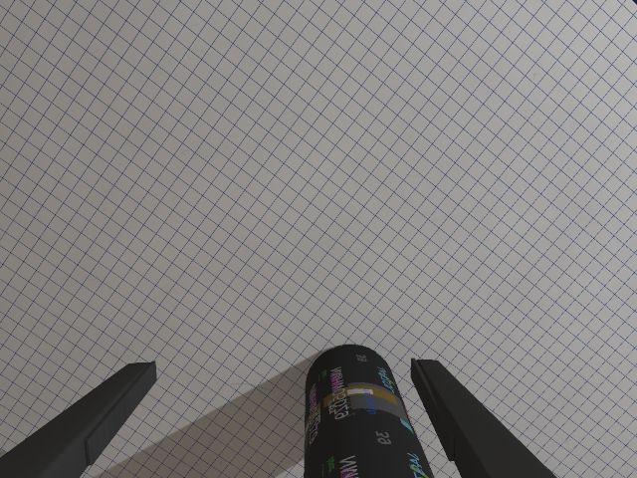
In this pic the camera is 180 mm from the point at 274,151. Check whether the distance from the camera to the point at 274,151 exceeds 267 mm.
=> No.
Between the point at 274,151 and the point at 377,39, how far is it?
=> About 62 mm.
